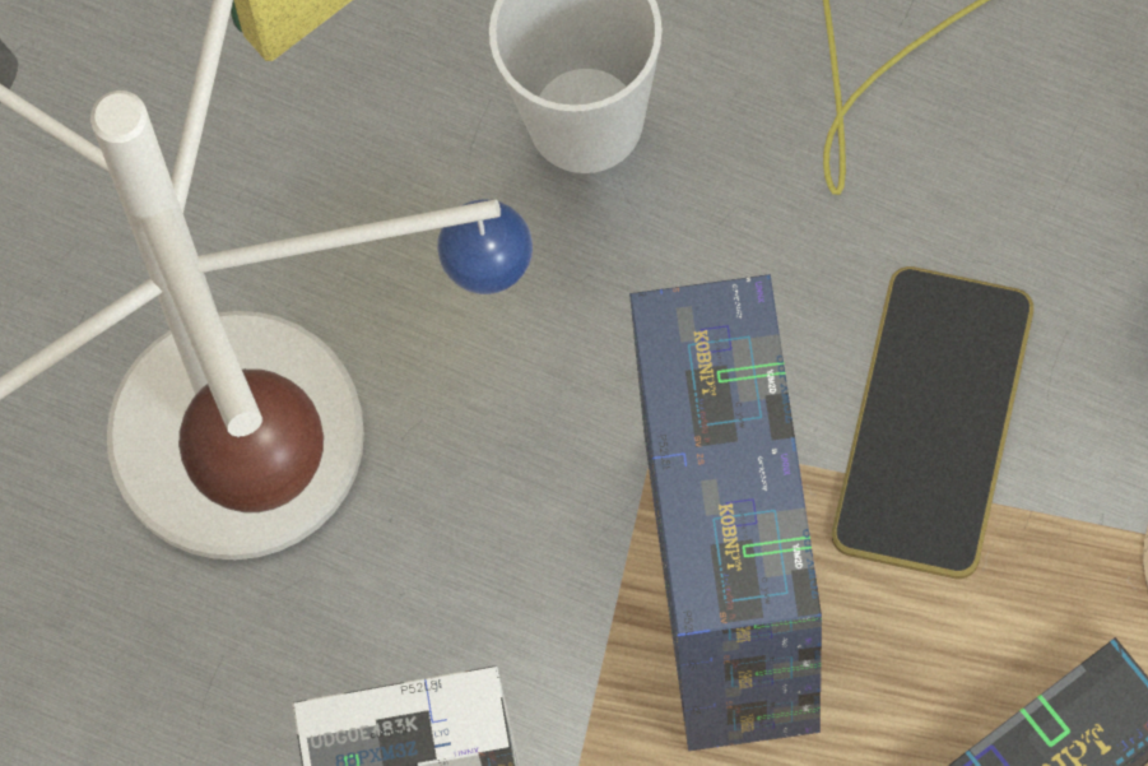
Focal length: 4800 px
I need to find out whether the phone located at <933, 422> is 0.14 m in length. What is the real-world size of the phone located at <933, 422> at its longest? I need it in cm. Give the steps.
Distance from the camera ~ 221.1 cm
Opposite edges: (901, 566), (964, 278)
Size in the image = sqrt((964 - 901)**2 + (566 - 278)**2) = 295 px
Real size = distance from the camera * size in the image / focal length = 221.1 * 295 / 4800 = 13.6 cm
